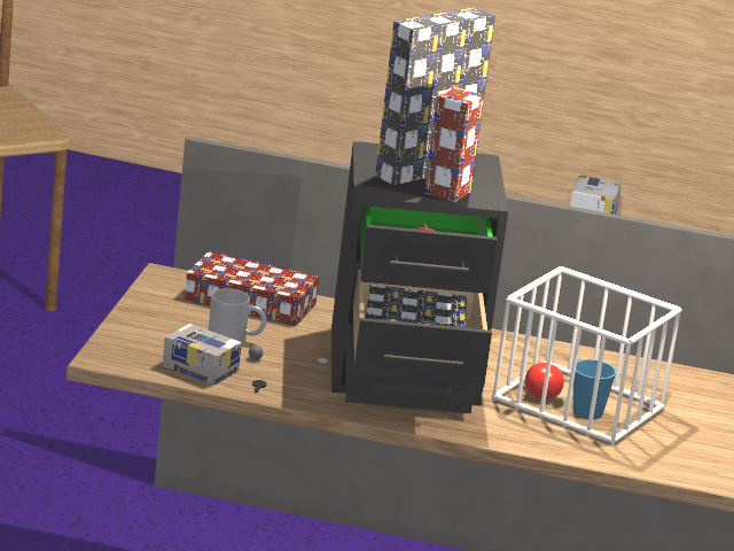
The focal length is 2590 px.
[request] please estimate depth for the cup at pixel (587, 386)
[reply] The camera is 4.78 m from the cup at pixel (587, 386).
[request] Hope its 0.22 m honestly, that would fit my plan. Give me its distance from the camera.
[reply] Looks like 4.78 m.
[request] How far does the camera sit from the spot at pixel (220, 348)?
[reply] Maybe 4.78 m.
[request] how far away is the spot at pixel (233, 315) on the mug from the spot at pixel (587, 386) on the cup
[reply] Straight line: 0.68 m.
